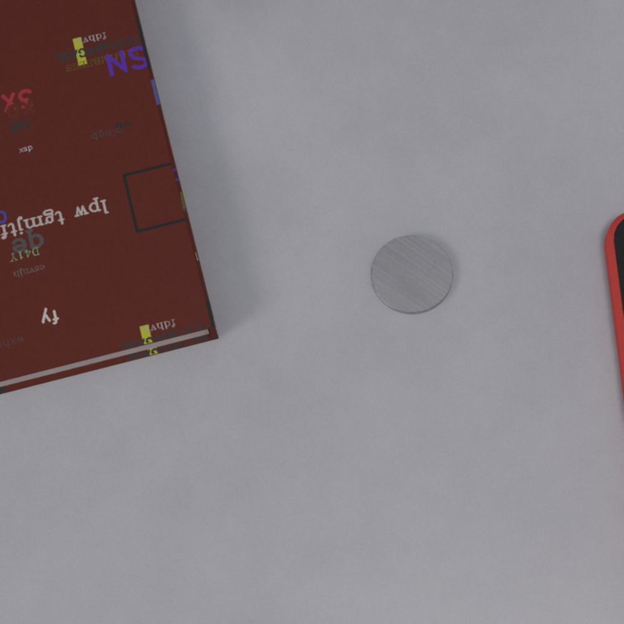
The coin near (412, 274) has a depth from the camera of 47.9 centimeters.
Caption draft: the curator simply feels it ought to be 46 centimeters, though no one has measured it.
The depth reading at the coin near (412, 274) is 47.9 centimeters.
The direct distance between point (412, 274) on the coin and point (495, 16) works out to 9.3 centimeters.
